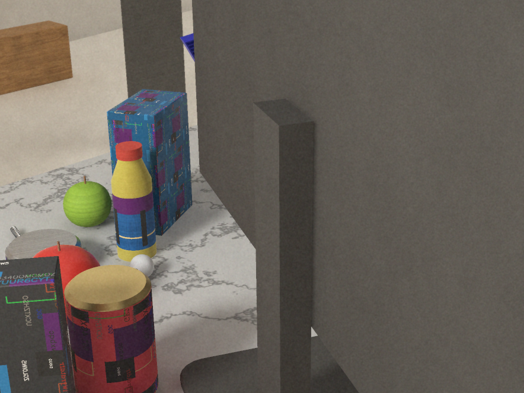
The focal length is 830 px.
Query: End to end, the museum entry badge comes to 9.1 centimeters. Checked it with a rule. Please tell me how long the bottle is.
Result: Around 13.3 centimeters, longest side.
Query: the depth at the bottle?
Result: That's 94.5 centimeters.
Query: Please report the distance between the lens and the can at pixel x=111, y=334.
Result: Approximately 68.7 centimeters.
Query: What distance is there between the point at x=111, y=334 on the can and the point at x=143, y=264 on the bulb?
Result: Around 23.8 centimeters, point to point.
